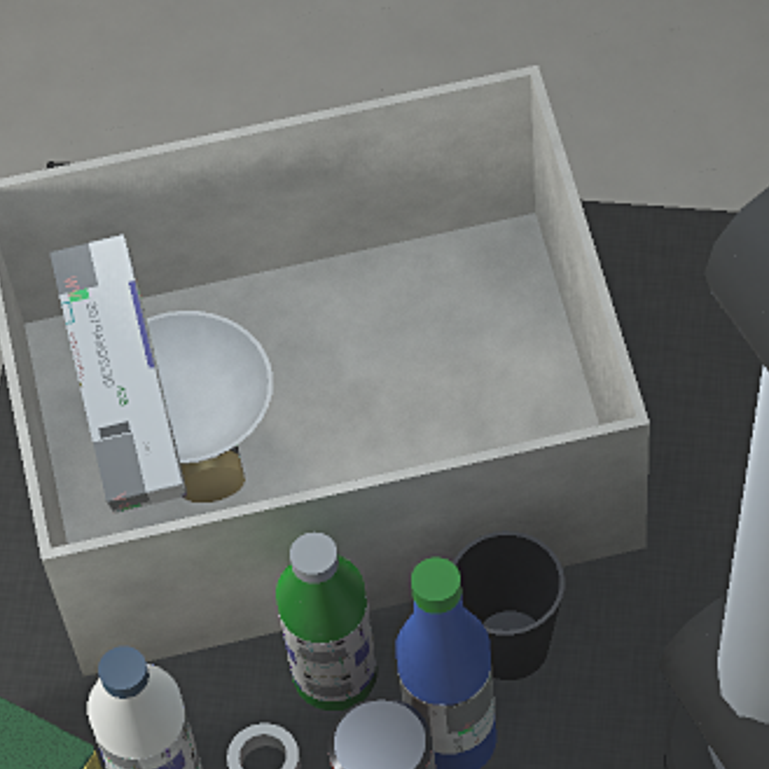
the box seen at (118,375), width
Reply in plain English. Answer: It's about 0.05 meters across.
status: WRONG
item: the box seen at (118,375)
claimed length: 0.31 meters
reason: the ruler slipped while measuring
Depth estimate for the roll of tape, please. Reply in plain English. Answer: It's 1.96 meters away.
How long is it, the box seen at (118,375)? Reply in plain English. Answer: It comes to about 0.18 meters.
